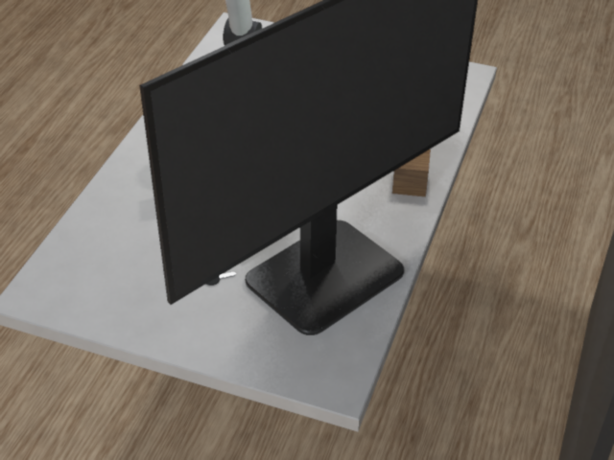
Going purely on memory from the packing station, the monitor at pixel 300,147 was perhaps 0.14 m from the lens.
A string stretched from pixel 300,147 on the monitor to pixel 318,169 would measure 0.07 m.
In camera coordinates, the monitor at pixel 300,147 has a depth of 1.4 m.
